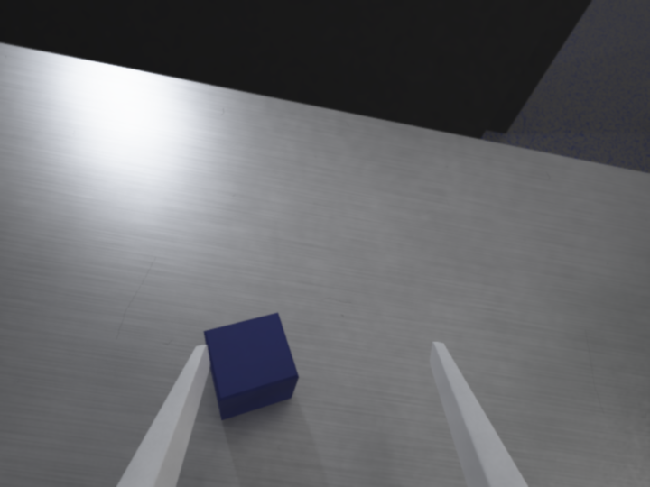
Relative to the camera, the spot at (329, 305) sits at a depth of 20 centimetres.
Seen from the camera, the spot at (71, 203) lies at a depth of 21 centimetres.
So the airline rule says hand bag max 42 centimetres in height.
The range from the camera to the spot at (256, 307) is 19 centimetres.
